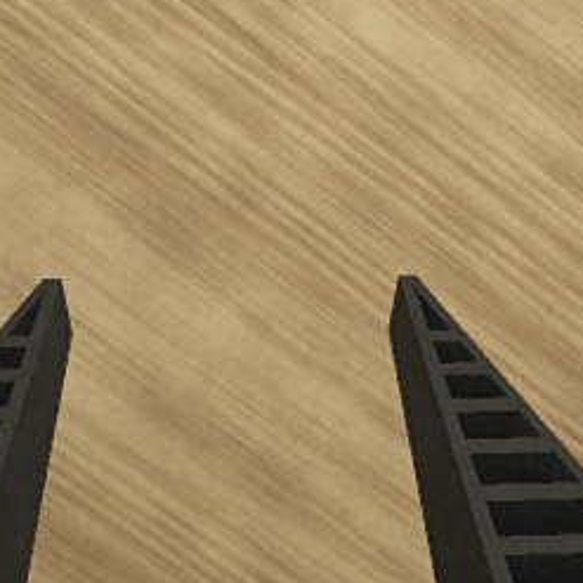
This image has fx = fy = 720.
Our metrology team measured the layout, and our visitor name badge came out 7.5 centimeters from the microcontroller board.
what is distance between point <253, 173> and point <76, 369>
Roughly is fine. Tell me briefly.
Somewhere around 13 centimeters.
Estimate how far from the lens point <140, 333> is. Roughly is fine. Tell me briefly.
36 centimeters.
